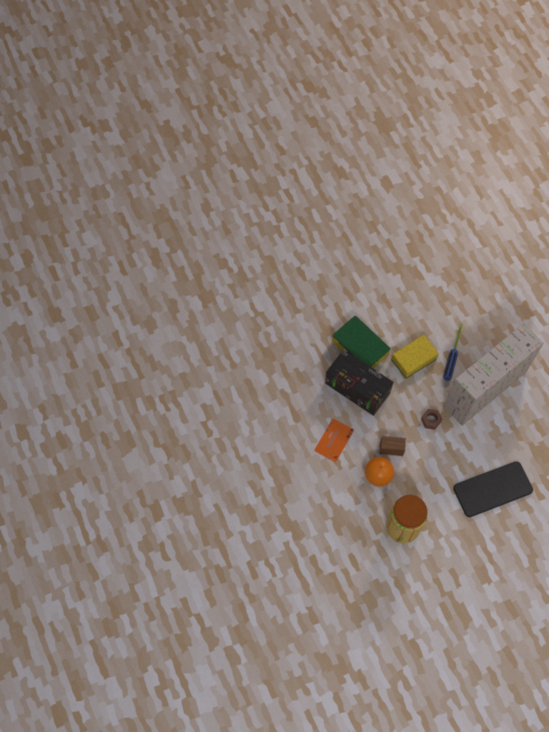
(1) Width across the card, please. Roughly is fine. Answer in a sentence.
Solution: My estimate is 5 cm.
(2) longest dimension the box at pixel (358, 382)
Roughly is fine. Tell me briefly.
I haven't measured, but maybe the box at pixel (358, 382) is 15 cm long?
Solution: 14 cm, roughly.
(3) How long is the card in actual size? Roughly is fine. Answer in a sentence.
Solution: It's about 8 cm long.
